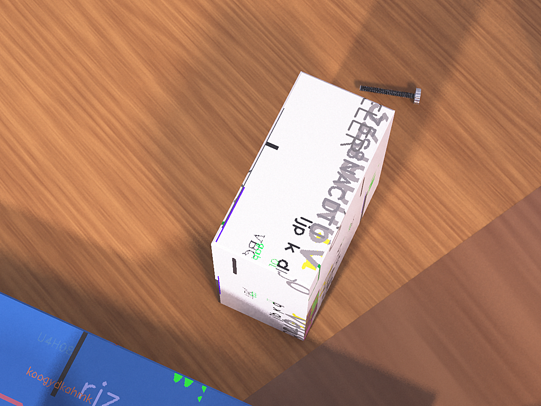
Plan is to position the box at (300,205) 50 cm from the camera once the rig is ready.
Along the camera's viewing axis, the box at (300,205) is 41.8 cm out.
